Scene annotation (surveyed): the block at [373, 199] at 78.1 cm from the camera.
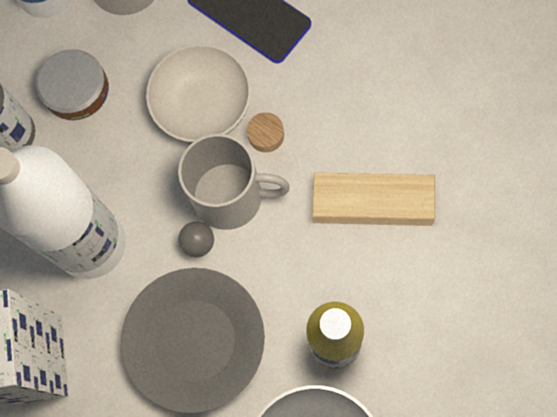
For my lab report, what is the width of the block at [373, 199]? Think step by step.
Depth = 78.1 cm, as given
Opposite edges: (373, 224), (374, 174)
Span in the image = sqrt((374 - 373)^2 + (224 - 174)^2) = 50 px
Focal length: about 900 px
True span = depth * span in the image / focal length = 78.1 * 50 / 900 = 4.3 cm
